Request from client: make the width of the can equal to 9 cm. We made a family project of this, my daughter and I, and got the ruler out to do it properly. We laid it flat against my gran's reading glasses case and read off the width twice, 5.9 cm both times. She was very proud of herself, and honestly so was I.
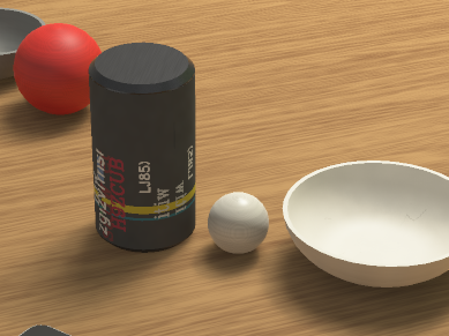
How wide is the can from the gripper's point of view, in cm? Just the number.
6.4

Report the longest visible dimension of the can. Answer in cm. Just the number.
13.3

